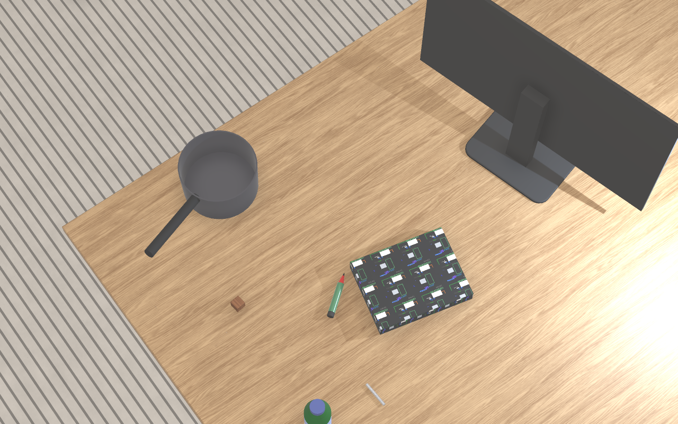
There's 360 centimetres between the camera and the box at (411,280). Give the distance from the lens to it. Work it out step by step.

Depth ≈ 360.0 cm (your figure)
No estimate is needed, so the answer is 360.0 cm.
